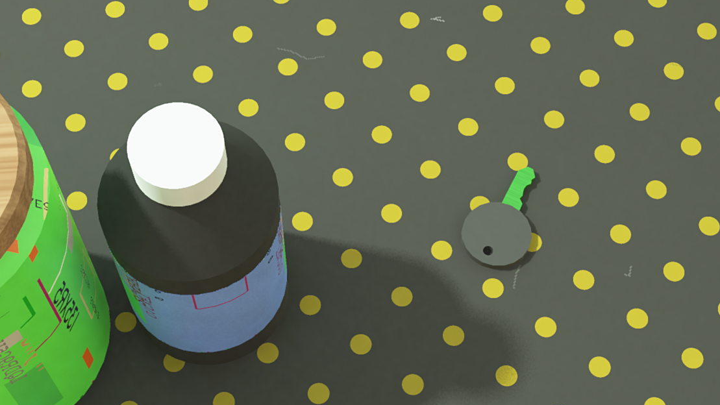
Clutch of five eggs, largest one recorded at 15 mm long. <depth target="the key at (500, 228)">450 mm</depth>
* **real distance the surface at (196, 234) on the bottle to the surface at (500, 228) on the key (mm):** 124
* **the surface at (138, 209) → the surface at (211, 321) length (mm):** 51
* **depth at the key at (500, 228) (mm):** 450
